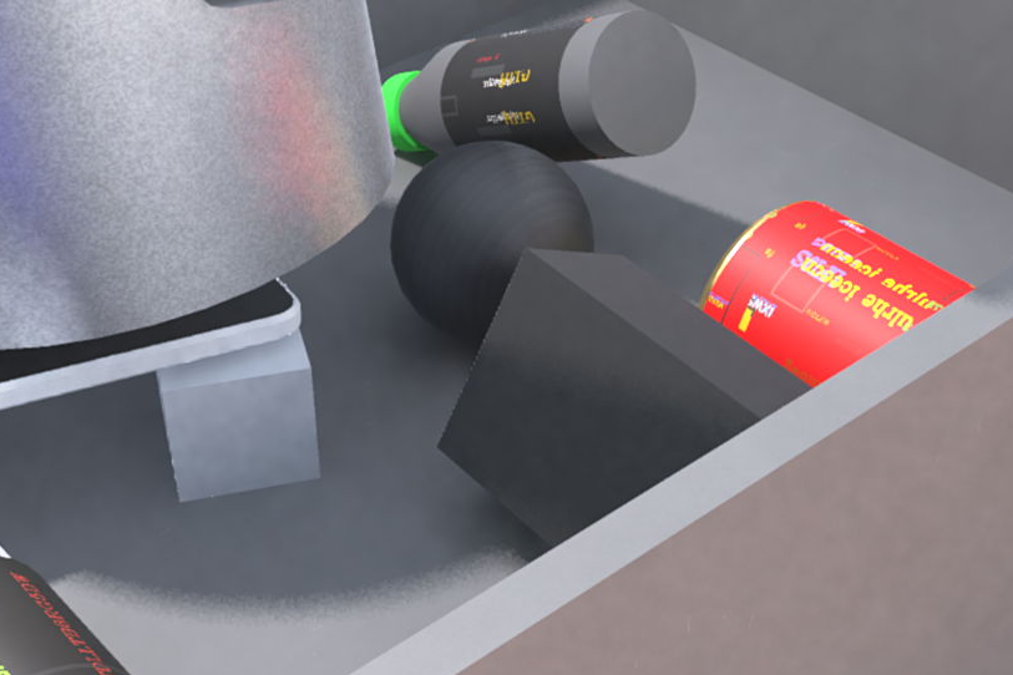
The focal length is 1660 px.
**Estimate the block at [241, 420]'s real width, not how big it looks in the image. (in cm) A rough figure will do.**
4 centimeters, roughly.

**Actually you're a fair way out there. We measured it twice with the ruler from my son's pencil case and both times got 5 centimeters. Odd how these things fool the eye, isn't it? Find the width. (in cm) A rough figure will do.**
From what you told me, 5 centimeters.

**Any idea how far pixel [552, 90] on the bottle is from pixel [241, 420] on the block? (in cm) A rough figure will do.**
18 centimeters

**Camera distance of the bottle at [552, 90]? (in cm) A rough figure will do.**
That's 62 centimeters.

